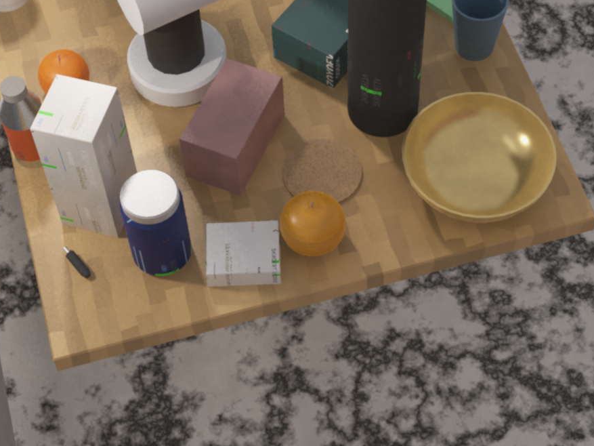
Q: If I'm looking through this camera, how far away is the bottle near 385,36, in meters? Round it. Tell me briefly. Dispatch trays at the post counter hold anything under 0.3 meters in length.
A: 1.5 meters or so.
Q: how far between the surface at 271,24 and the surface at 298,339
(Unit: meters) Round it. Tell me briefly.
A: approx 0.7 meters
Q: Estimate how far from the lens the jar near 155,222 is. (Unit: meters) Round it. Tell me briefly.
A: Approximately 1.5 meters.
